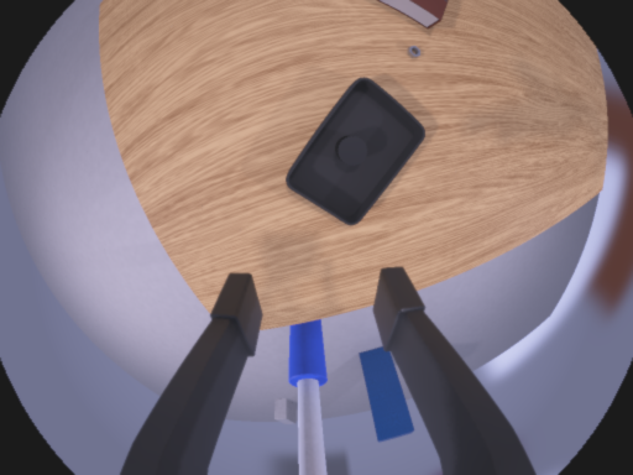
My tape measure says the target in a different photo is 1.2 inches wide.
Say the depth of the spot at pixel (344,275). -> 11 inches from the camera.
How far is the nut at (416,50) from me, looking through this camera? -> 5.7 inches, roughly.
